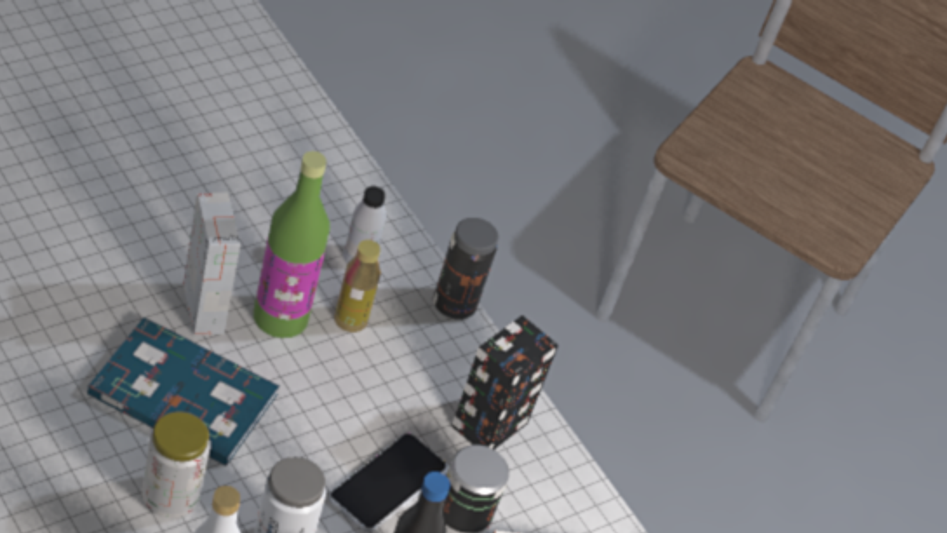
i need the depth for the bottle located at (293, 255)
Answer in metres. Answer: 2.53 m
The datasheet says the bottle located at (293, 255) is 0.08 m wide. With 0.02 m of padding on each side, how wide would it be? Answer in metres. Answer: 0.12 m
